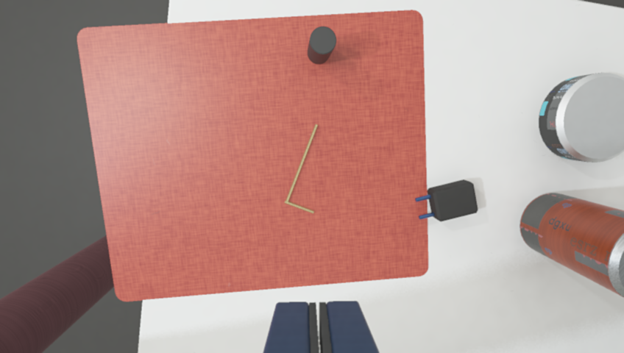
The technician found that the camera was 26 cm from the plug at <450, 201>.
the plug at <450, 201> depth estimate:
26 cm
